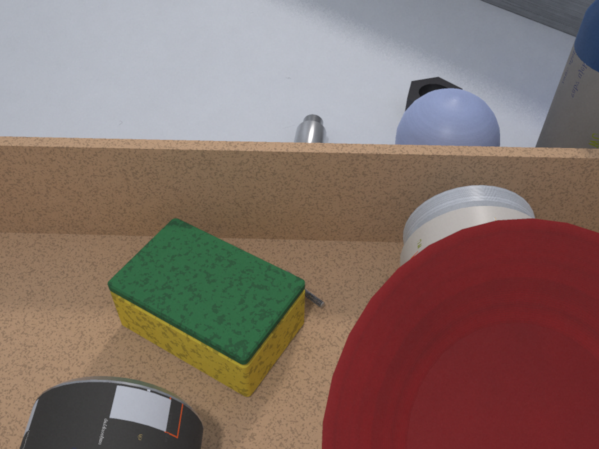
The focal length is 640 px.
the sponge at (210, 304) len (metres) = 0.095
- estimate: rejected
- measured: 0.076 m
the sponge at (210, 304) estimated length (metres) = 0.076
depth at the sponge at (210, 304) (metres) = 0.258
